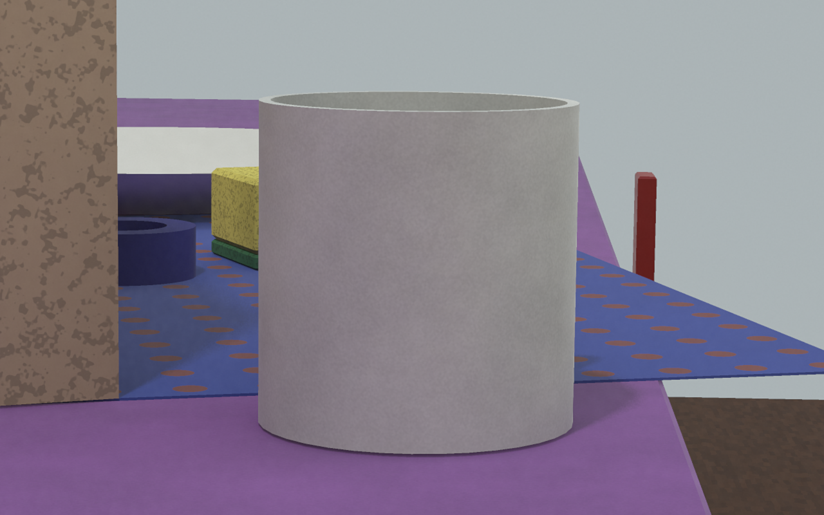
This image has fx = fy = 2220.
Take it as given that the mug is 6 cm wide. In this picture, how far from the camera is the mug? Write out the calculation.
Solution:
Physical size ≈ 6.0 cm (given)
Endpoints: (258, 270), (576, 274)
Apparent size = √((576 − 258)² + (274 − 270)²) = 318 px
Depth = focal length × physical size / apparent size = 2220 × 6.0 / 318 = 41.9 cm
